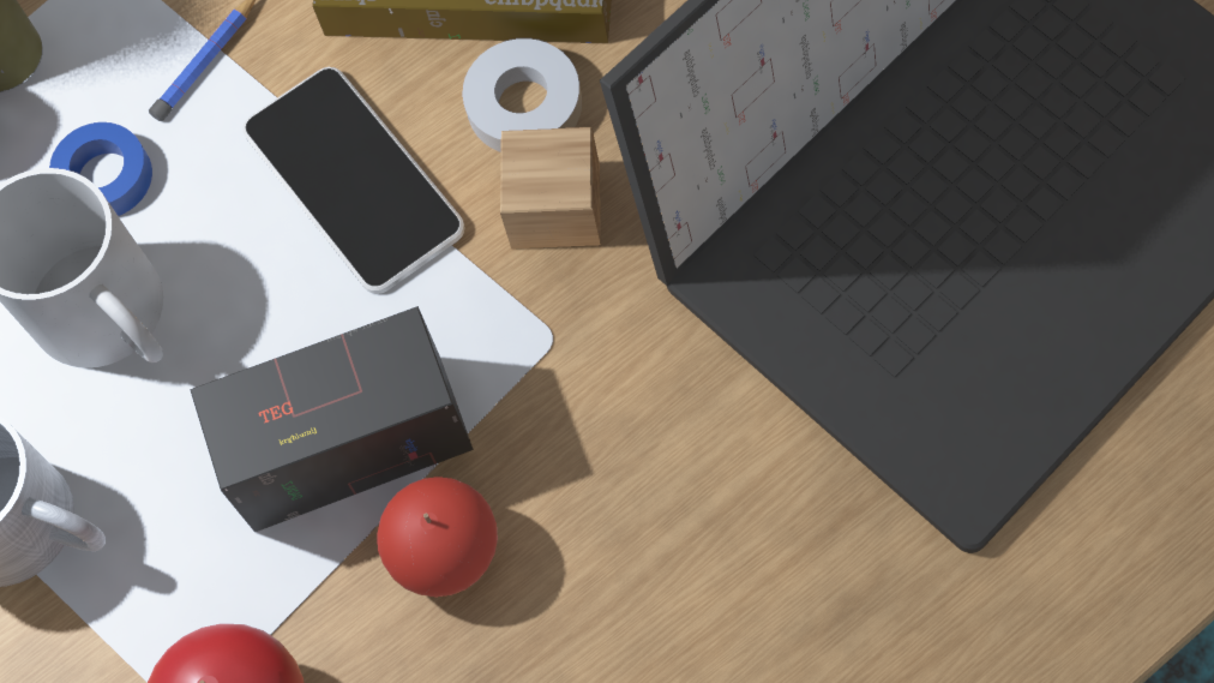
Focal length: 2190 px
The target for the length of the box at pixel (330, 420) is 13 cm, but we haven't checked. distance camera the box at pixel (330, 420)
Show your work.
Actual size ~ 13.0 cm
Endpoints: (212, 464), (447, 378)
Apparent size = sqrt((447 - 212)**2 + (464 - 378)**2) = 250 px
Depth = focal length * actual size / apparent size = 2190 * 13.0 / 250 = 113.9 cm
